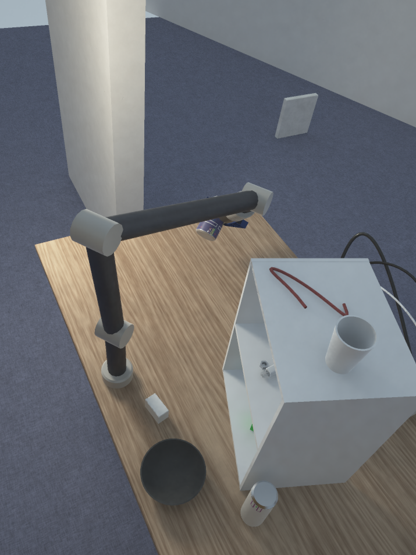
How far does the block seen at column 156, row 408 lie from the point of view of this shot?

That's 108.7 cm.

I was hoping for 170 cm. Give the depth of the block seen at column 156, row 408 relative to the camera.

108.7 cm.

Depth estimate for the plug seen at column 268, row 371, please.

Roughly 96.7 cm from the viewpoint.

